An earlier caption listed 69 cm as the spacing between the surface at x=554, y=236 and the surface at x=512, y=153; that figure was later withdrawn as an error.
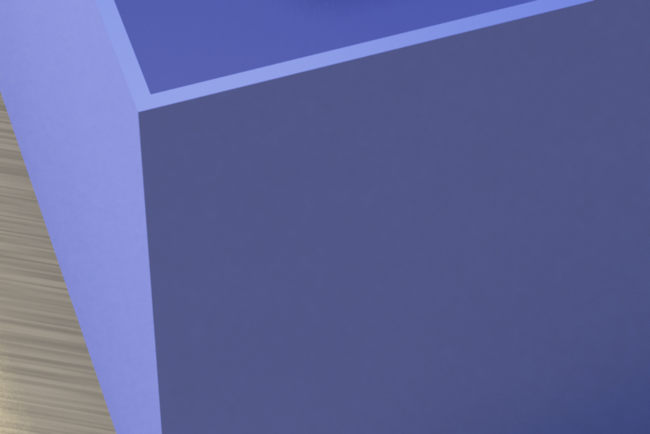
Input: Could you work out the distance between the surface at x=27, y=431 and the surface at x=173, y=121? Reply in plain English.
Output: My estimate is 22.8 cm.
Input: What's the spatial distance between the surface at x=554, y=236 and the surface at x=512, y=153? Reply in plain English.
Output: Straight line: 4.2 cm.
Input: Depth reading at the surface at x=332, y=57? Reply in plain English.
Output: 54.1 cm, roughly.
